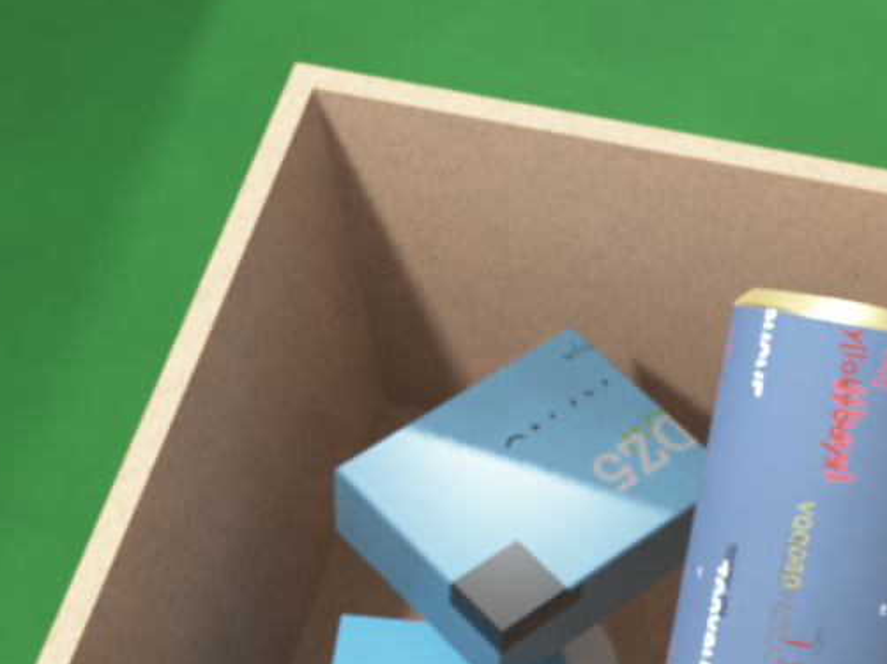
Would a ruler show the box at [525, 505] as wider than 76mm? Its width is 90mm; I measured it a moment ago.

yes

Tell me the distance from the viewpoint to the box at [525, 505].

The box at [525, 505] has a depth from the camera of 689mm.

